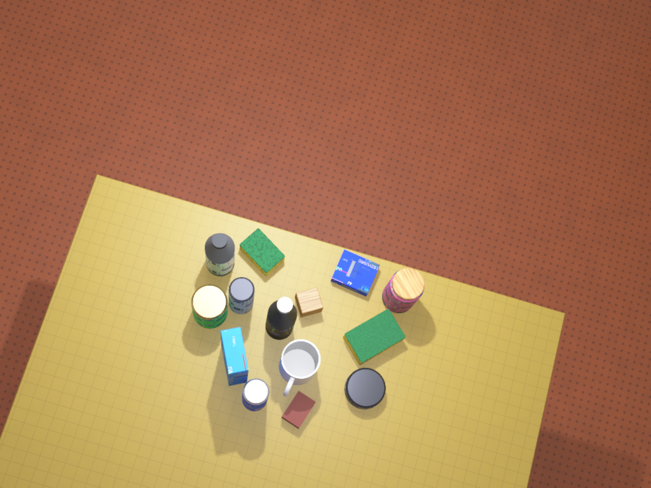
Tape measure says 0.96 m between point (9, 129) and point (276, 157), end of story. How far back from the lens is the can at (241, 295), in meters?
Measured from the camera, the can at (241, 295) is 2.56 m away.
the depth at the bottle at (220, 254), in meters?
In camera coordinates, the bottle at (220, 254) has a depth of 2.56 m.
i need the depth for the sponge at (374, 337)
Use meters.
In camera coordinates, the sponge at (374, 337) has a depth of 2.68 m.
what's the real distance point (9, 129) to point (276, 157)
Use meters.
Taking depth into account, point (9, 129) and point (276, 157) are 0.96 m apart.
